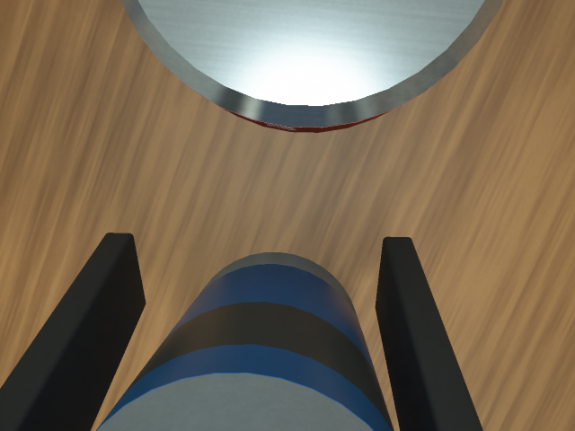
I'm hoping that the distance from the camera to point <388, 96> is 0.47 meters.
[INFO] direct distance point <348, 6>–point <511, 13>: 0.06 meters
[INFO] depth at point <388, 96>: 0.1 meters
